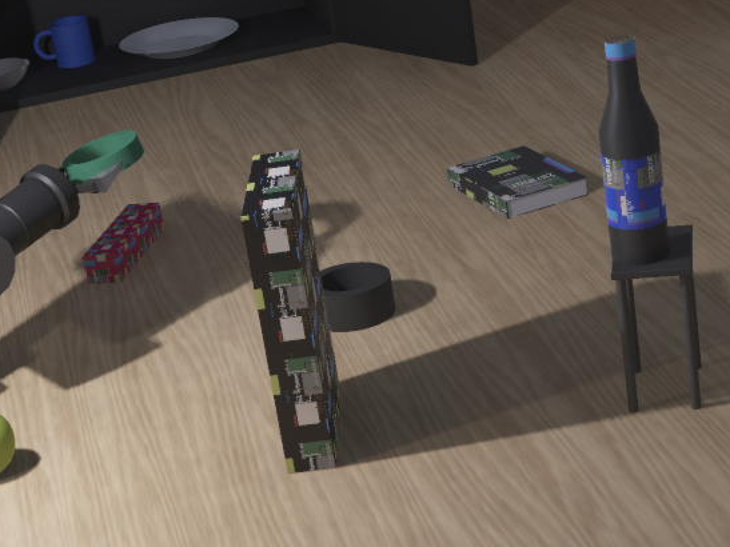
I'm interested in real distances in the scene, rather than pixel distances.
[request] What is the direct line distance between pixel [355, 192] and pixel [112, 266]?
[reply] Around 40 centimeters.
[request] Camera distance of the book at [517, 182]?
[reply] Around 265 centimeters.
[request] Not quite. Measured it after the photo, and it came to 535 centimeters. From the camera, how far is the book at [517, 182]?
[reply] 535 centimeters.
